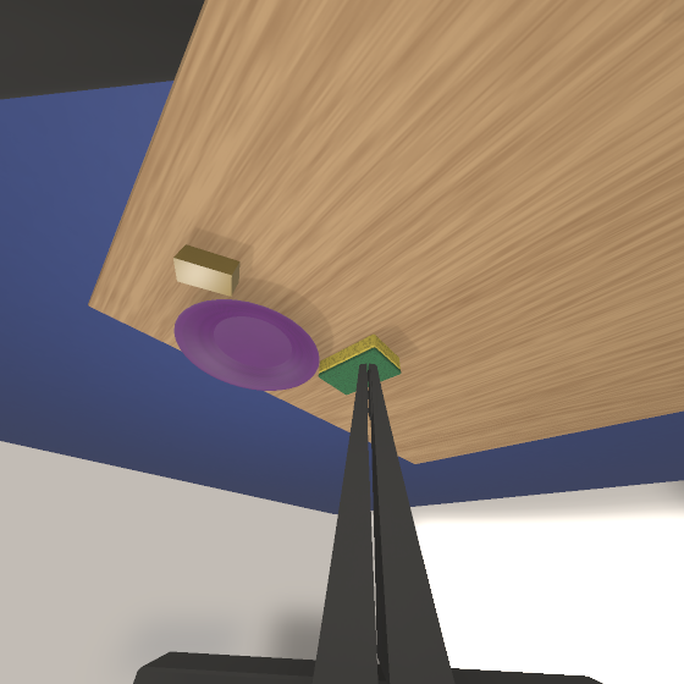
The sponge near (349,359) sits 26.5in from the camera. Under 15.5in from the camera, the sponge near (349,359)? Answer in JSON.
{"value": false}
